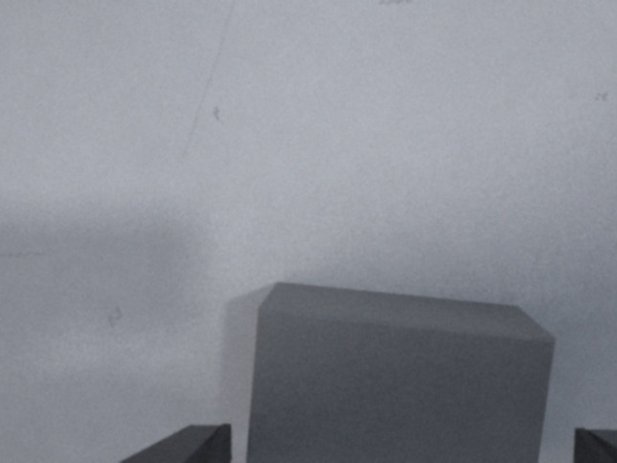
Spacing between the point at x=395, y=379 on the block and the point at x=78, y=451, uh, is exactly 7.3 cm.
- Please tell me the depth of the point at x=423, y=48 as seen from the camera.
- 10.4 cm.
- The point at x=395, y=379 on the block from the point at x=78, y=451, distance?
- 7.3 cm.
